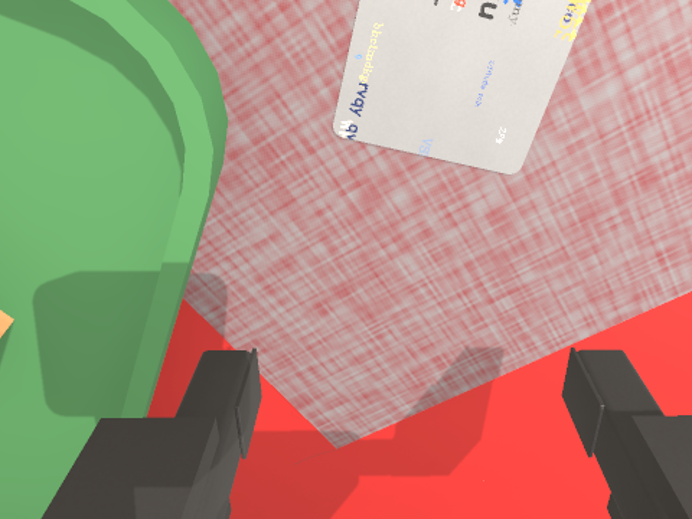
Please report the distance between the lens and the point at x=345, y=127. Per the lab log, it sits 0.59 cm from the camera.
0.59 cm can't be right. It looks like about 15.4 cm.
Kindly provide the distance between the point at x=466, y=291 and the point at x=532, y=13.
8.5 cm
